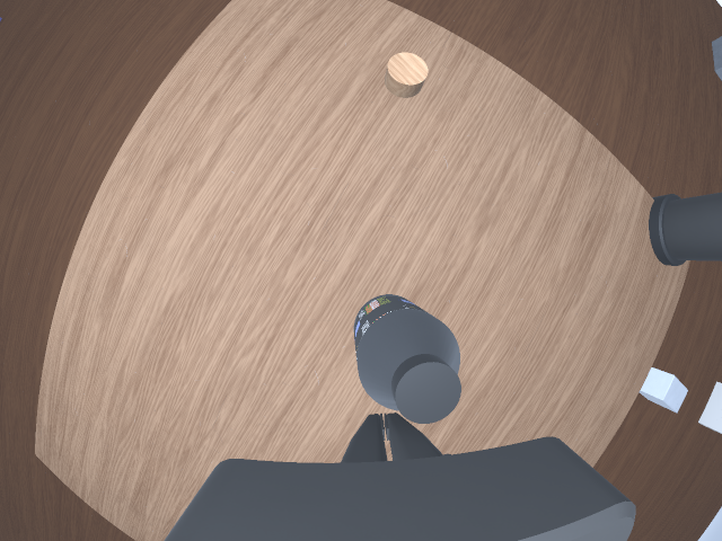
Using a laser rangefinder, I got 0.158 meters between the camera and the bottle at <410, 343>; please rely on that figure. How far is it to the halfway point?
0.079 meters
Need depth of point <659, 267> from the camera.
0.291 meters
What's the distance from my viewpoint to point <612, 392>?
0.292 meters
